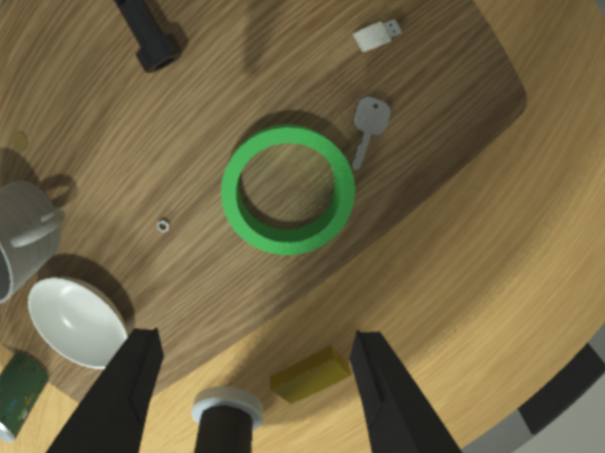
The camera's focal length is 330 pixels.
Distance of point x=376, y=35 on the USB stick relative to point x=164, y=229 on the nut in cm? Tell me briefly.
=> Just about 22.8 cm.
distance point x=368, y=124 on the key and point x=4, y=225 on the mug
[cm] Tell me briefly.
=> About 29.4 cm apart.
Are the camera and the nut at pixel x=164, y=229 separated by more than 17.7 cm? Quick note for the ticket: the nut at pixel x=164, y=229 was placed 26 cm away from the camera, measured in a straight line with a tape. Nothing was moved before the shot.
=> Yes
